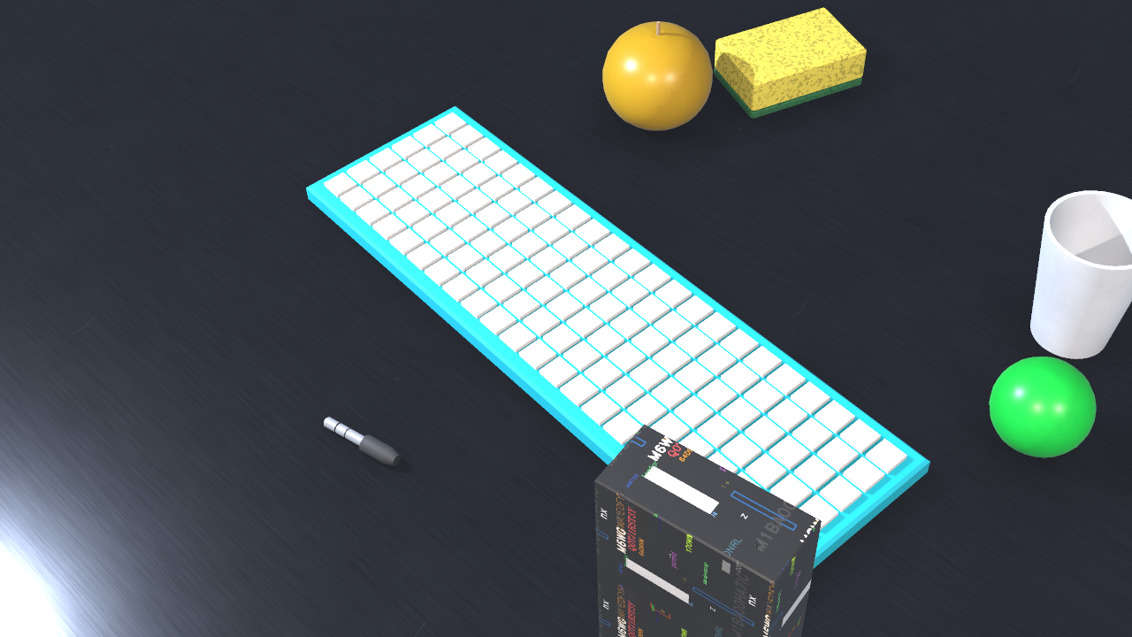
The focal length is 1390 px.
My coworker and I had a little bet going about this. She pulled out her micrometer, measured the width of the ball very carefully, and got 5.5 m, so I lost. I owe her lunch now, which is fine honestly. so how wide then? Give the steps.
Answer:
5.5 m can't be right, so I'll go by the picture.
Distance: about 76.3 cm
Endpoints: (990, 406), (1095, 406)
Apparent size = 1095 - 990 = 105 px
Real size = distance * apparent size / focal length = 76.3 * 105 / 1390 = 5.8 cm
